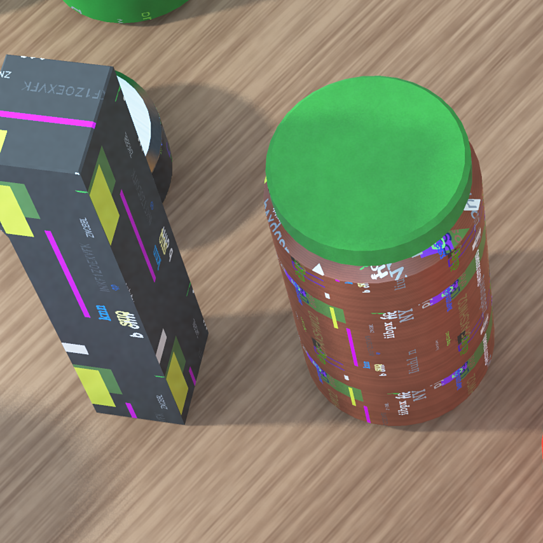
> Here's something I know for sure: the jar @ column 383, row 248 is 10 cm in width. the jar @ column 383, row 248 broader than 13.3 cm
No.
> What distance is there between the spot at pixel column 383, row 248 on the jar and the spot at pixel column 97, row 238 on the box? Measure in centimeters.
12.6 cm.
